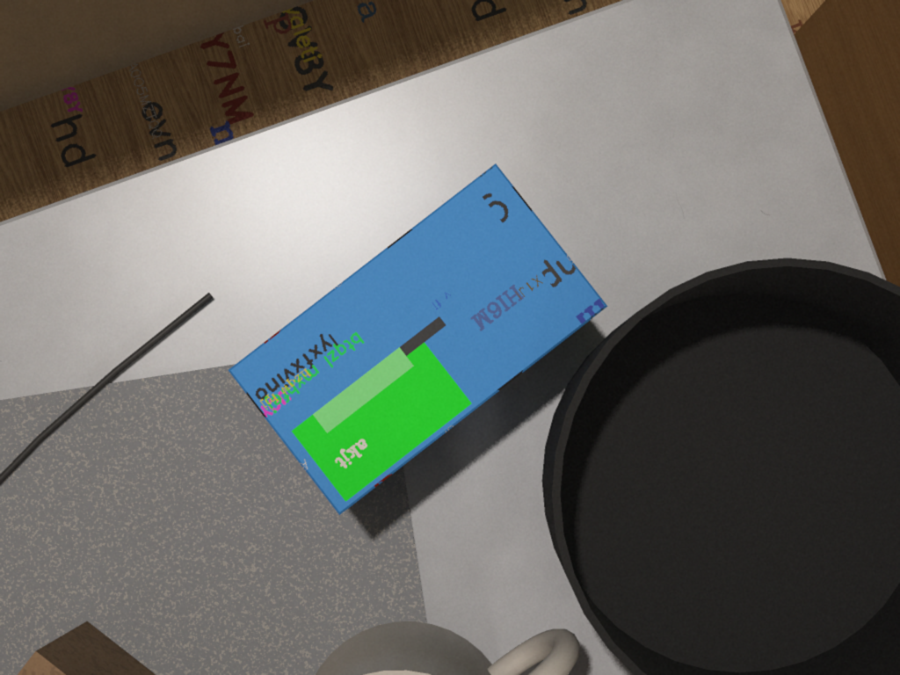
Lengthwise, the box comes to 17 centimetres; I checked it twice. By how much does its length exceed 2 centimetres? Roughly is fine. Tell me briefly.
That comes to 15 centimetres.
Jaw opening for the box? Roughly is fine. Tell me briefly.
For the box, the width is 9 centimetres.
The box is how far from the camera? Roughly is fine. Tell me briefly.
The z-distance from the camera to the box is 72 centimetres.
